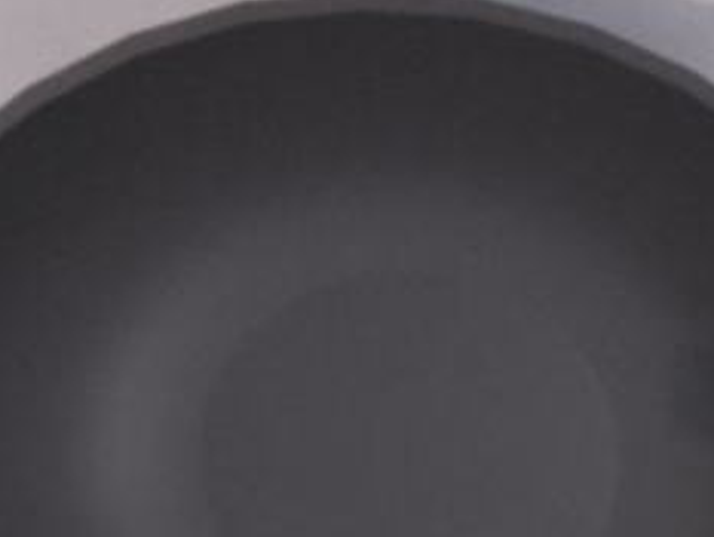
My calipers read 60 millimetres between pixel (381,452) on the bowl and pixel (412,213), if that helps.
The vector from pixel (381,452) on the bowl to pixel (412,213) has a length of 60 millimetres.
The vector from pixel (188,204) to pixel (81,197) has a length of 24 millimetres.
